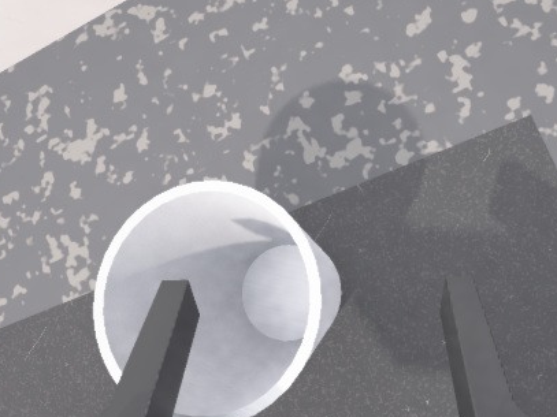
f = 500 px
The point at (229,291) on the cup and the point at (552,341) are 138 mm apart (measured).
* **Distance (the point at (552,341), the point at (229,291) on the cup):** 138 mm
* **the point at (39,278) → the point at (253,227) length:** 136 mm
